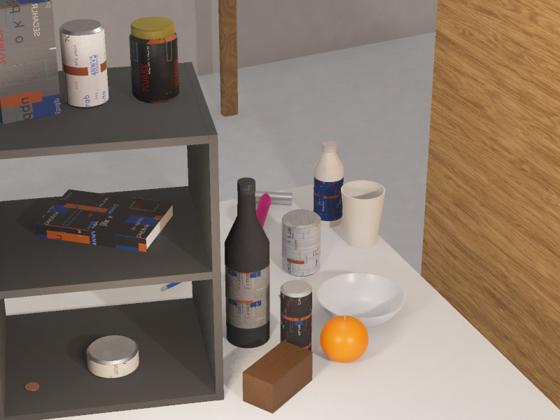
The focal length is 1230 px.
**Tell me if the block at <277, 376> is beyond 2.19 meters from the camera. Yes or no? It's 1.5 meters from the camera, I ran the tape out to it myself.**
no

